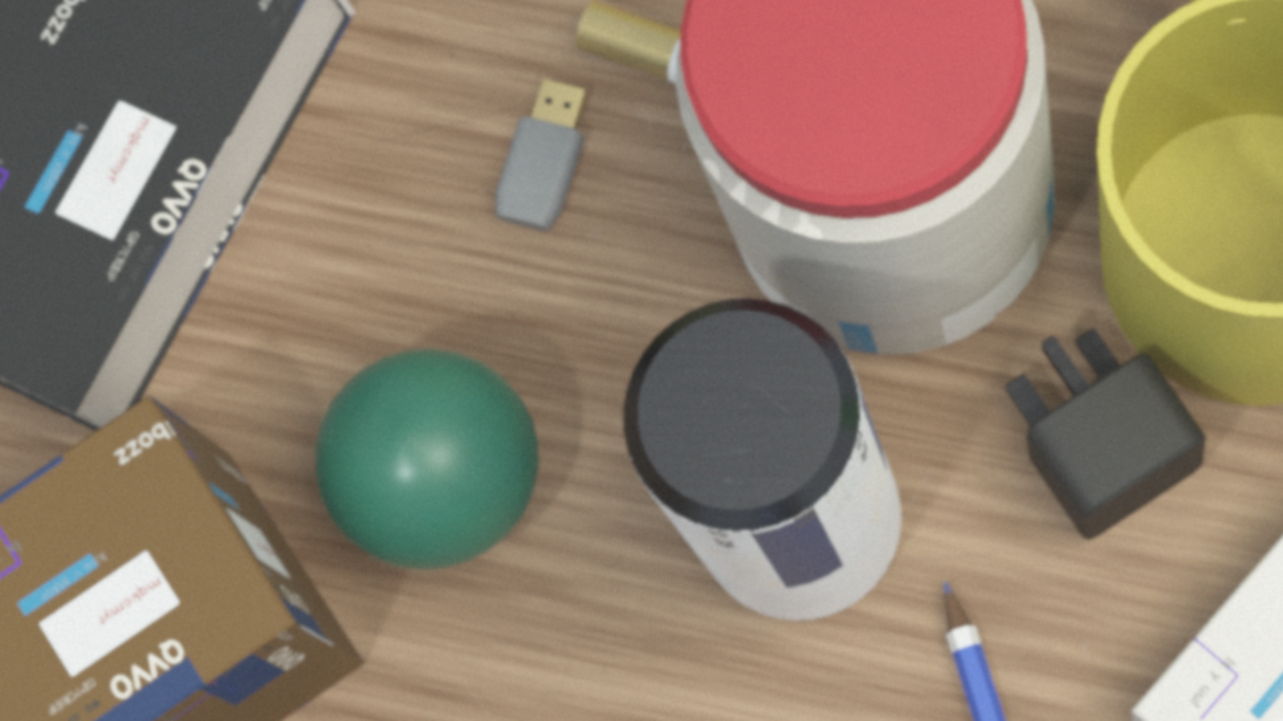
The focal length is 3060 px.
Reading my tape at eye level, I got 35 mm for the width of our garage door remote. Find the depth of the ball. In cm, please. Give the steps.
True size: about 5.5 cm
Edges: (315, 459), (537, 459)
Size in pixels = 537 - 315 = 222 px
Distance from the camera = focal length * true size / size in pixels = 3060 * 5.5 / 222 = 75.8 cm
